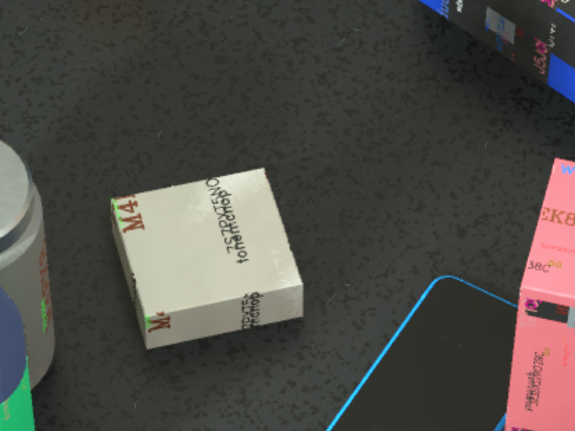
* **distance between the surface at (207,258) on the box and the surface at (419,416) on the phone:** 0.13 meters.
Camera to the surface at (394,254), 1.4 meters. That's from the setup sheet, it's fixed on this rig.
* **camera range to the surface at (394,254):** 1.4 meters.
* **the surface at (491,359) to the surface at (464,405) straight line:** 0.03 meters.
